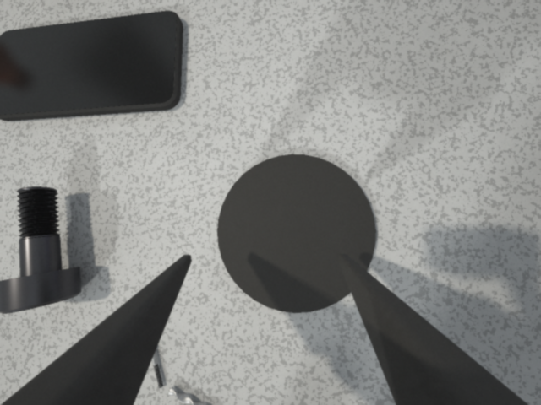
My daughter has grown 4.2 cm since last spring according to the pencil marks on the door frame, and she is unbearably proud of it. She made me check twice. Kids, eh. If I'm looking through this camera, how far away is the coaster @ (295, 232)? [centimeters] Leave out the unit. 14.7
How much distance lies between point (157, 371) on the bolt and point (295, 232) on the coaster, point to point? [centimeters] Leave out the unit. 12.6
